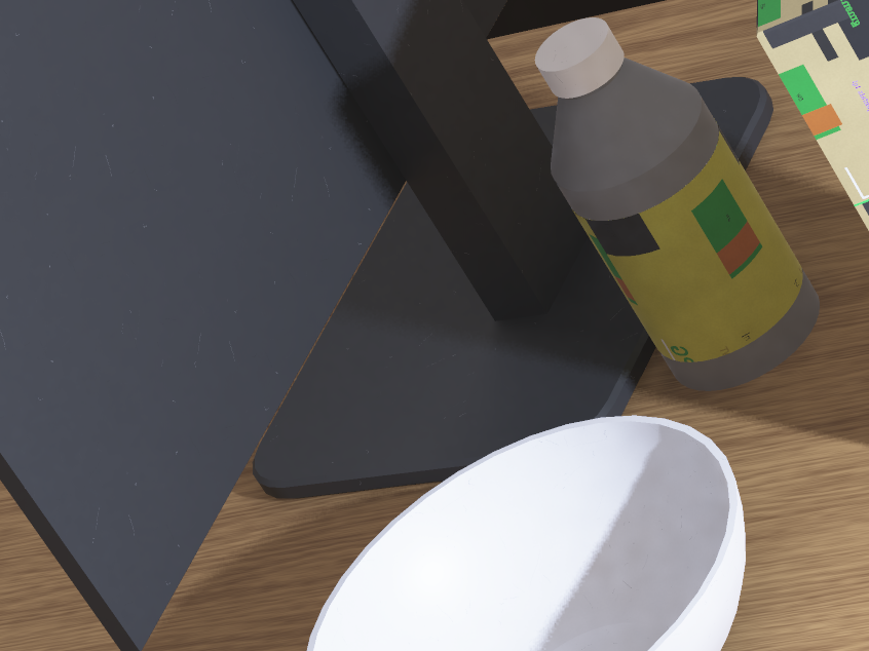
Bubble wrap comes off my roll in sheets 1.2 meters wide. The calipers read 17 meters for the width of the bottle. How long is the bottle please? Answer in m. ~0.15 meters
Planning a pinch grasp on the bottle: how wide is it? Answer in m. I think there's been a mix-up: it looks like 0.06 meters, not 17 meters.
